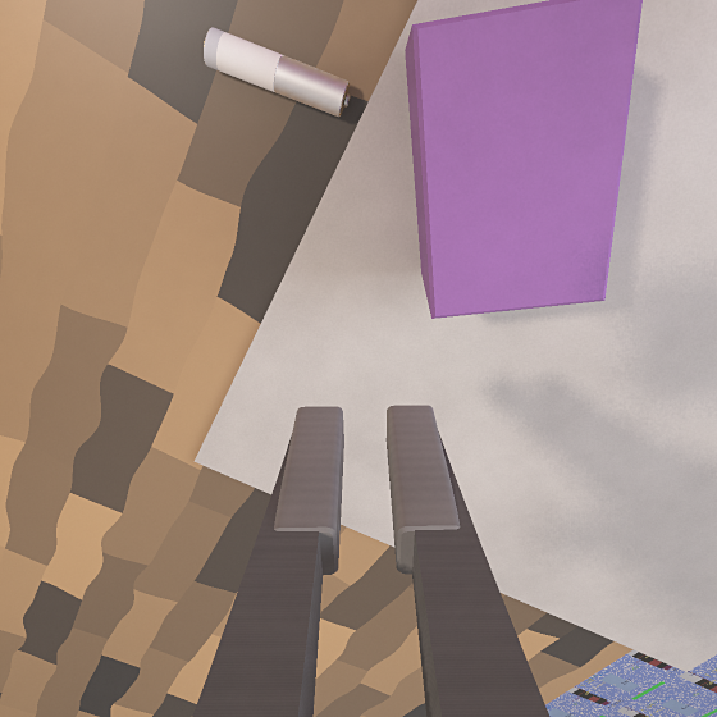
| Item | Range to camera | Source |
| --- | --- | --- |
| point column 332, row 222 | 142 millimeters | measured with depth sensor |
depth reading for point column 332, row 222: 142 millimeters.
